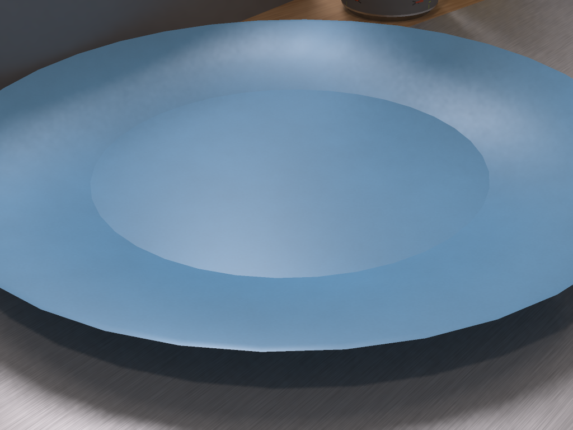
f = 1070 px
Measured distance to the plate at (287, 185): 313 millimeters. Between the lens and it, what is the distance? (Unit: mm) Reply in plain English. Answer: It's 313 millimeters.
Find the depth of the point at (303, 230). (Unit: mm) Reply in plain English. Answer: 291 millimeters.
